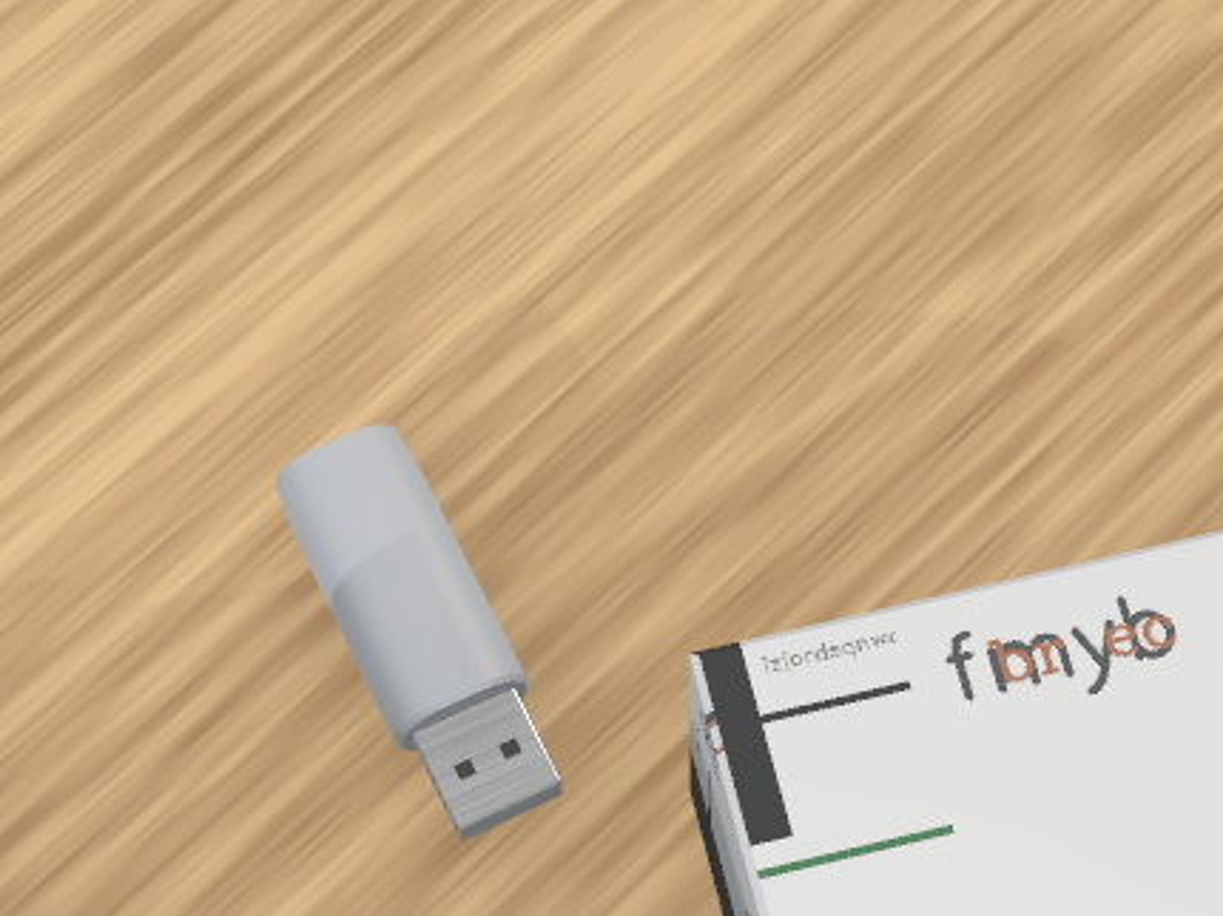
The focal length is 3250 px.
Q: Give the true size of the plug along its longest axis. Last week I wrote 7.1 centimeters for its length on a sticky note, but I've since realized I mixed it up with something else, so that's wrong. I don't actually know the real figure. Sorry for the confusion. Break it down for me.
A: Depth ~ 34.8 cm
Edge pixels: (327, 442), (514, 816)
Size in the image = sqrt((514 - 327)**2 + (816 - 442)**2) = 418 px
Physical size = depth * size in the image / focal length = 34.8 * 418 / 3250 = 4.5 cm
